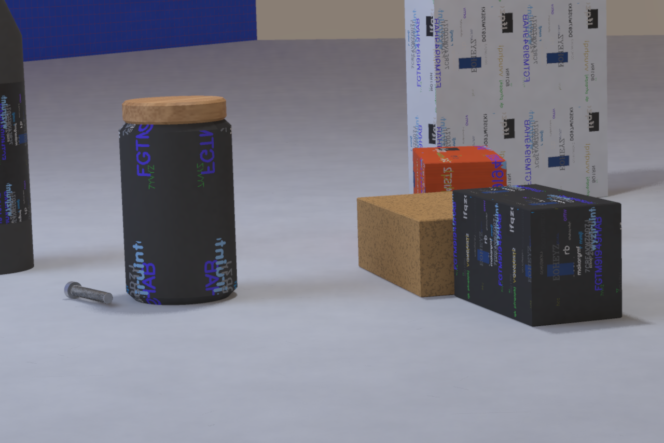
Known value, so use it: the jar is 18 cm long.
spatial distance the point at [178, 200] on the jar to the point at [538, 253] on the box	32 cm
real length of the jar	18 cm
